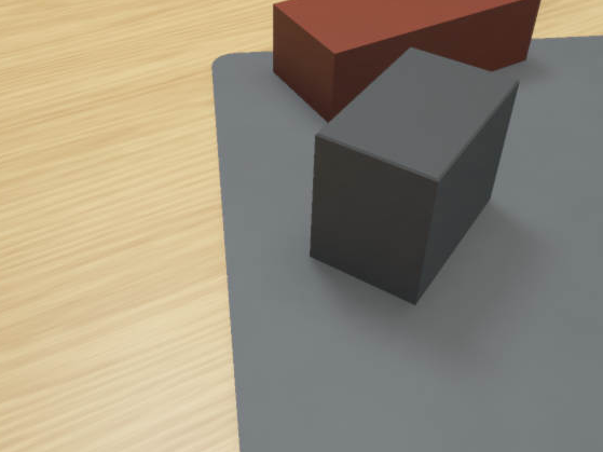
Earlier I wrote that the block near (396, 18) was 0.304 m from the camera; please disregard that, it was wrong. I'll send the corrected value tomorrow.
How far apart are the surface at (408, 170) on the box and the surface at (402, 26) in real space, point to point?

Approx. 0.146 m.

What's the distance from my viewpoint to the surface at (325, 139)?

Approx. 0.267 m.

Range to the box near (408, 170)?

Approx. 0.255 m.

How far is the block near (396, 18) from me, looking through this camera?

Approx. 0.381 m.

